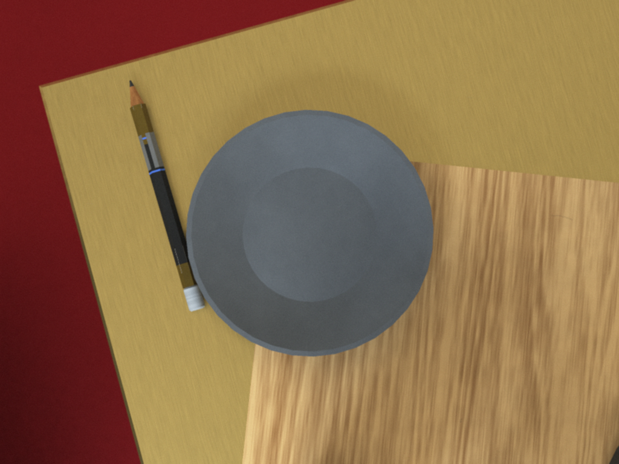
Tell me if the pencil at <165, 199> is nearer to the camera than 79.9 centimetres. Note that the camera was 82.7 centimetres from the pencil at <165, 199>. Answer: no
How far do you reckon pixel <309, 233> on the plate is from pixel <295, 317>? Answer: 5.7 centimetres
